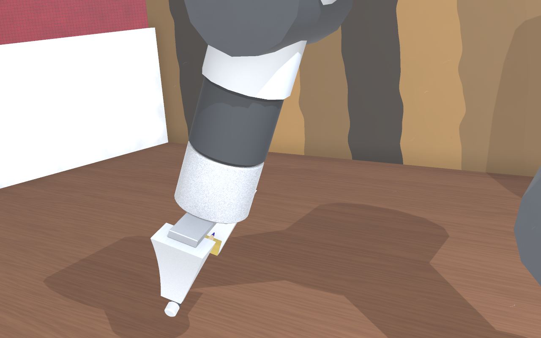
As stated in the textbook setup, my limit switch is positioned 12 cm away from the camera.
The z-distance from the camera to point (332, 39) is 129 cm.
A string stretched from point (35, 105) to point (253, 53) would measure 100 cm.
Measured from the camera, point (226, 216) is 54 cm away.
